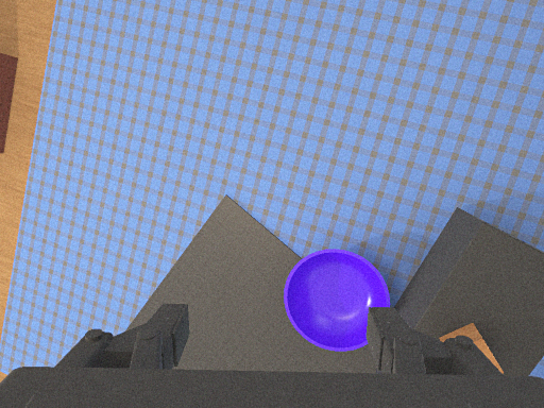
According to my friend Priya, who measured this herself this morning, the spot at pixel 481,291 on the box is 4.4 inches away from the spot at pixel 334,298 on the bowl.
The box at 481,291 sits 8.2 inches from the camera.
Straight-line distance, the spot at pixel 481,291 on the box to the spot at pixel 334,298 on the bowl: 4.4 inches.
